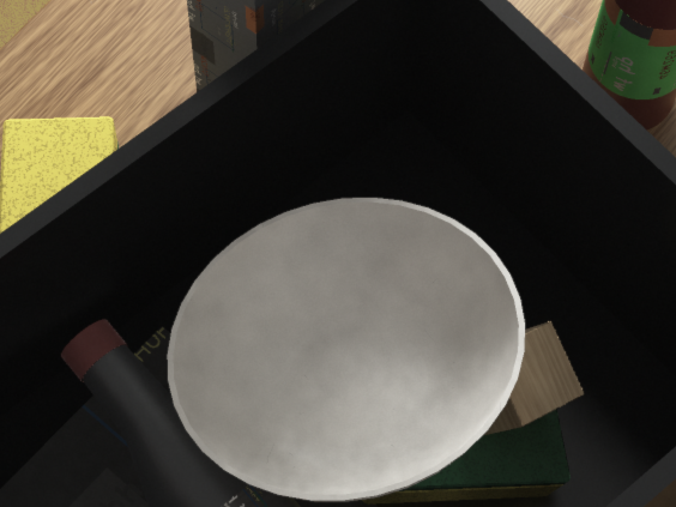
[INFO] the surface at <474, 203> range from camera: 99.9 cm
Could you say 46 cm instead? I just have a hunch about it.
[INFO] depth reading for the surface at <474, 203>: 99.9 cm
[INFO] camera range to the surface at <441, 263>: 84.7 cm
